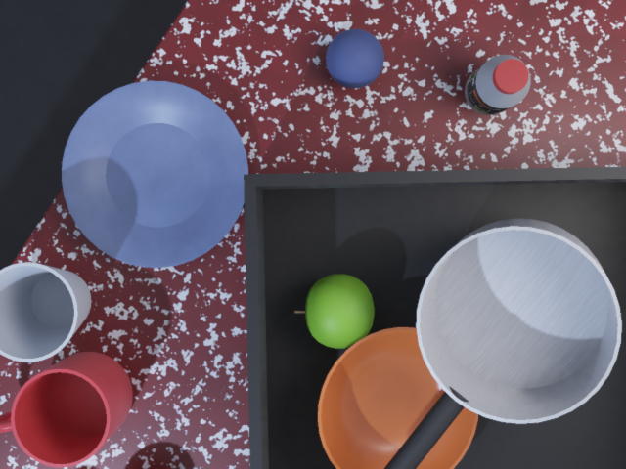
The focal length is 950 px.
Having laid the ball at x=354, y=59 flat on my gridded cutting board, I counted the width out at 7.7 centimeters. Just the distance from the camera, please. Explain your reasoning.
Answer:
Actual size ≈ 7.7 cm, as given
Opposite edges: (326, 58), (383, 58)
Apparent size = 383 - 326 = 57 px
Depth = focal length · actual size / apparent size = 950 · 7.7 / 57 = 128.3 cm
